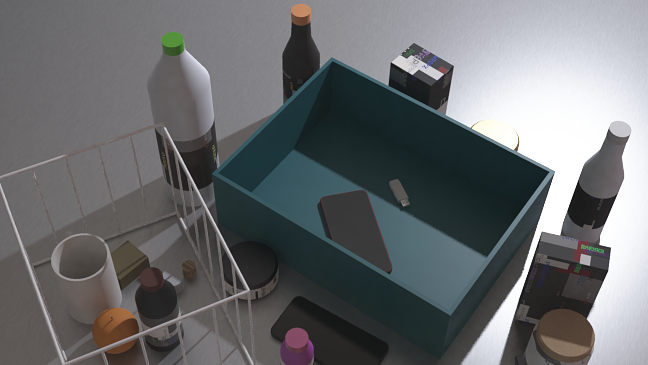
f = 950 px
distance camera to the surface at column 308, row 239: 1.32 metres.
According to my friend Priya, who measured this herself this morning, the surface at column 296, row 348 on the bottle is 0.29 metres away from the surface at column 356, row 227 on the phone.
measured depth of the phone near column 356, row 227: 1.46 metres.
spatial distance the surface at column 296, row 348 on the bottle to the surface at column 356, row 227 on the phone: 0.29 metres.
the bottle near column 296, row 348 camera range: 1.23 metres.
